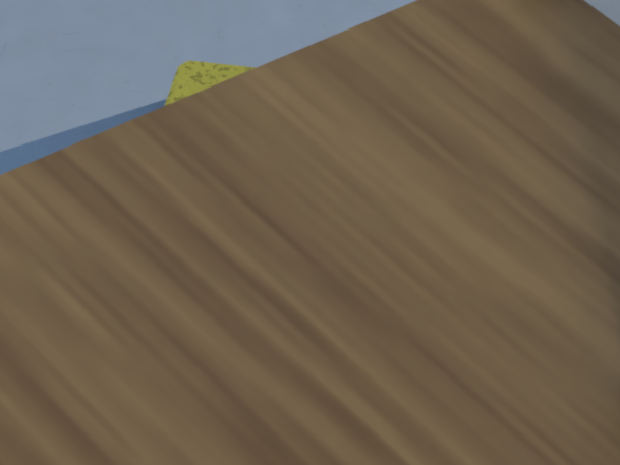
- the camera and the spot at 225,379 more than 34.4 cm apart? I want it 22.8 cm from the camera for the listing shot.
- yes
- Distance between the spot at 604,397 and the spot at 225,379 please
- 5.1 cm
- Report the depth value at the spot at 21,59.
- 241.8 cm
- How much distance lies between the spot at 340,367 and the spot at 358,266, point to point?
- 2.2 cm
